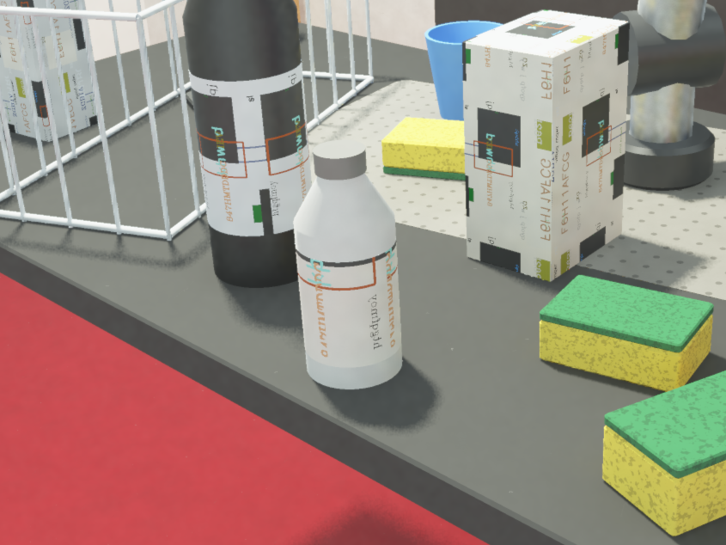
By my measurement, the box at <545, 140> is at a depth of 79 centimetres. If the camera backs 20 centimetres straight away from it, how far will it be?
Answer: 99 centimetres
